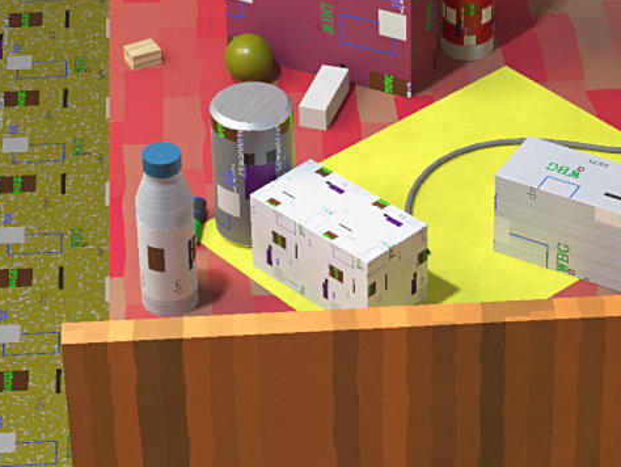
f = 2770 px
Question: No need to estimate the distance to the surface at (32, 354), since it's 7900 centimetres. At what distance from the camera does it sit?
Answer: I think there's been a mix-up: it looks like 353 centimetres, not 7900 centimetres.

